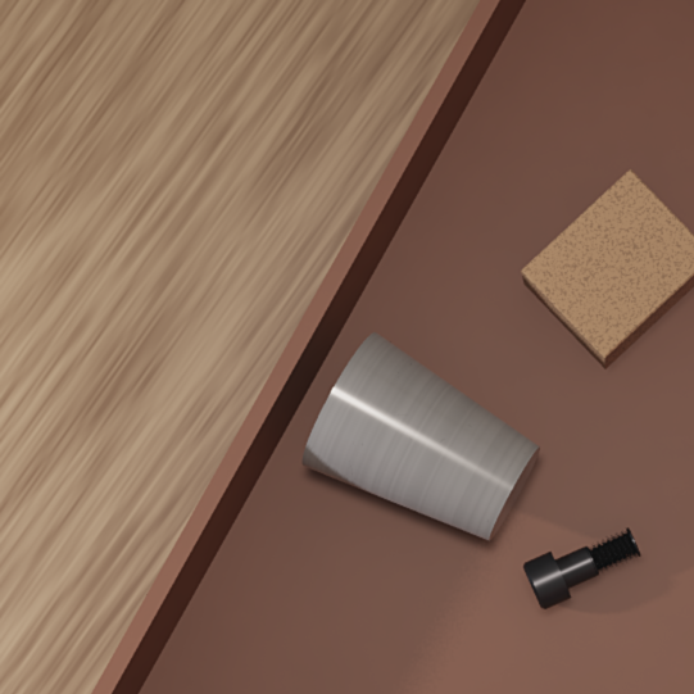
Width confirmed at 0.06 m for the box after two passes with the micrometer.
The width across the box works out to 0.06 m.
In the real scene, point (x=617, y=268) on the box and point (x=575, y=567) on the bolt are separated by 0.12 m, point to point.
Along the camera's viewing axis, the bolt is 1.26 m out.
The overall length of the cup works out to 0.08 m.
